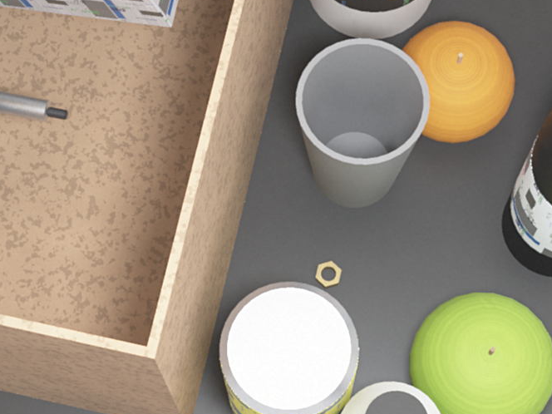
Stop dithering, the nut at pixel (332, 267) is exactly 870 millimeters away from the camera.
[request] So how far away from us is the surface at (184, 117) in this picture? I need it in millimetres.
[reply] 899
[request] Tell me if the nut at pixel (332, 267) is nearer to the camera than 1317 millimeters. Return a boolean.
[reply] True
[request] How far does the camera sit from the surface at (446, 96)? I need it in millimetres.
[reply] 843
